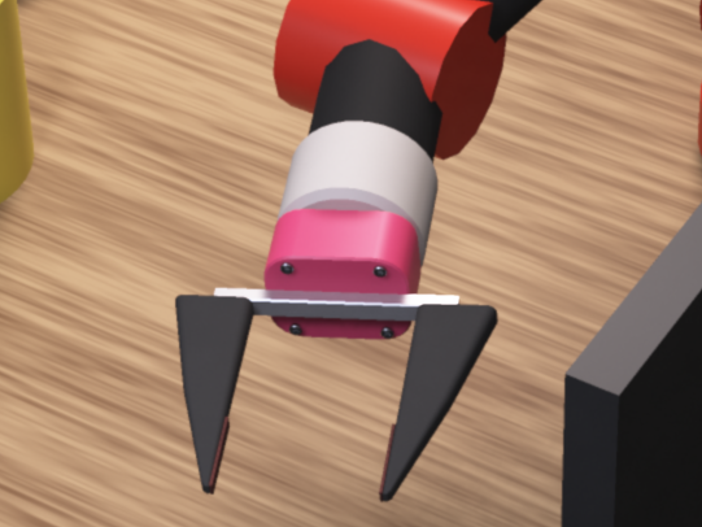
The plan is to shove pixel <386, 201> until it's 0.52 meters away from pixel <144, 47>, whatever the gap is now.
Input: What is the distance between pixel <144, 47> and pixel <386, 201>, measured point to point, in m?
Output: 0.4 meters
